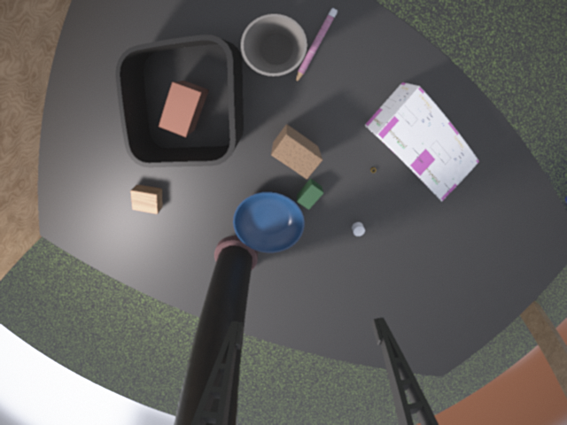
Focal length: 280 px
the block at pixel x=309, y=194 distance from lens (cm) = 47.1
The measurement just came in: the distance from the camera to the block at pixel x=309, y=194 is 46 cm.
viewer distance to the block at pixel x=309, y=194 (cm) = 46
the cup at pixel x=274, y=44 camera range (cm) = 36.1
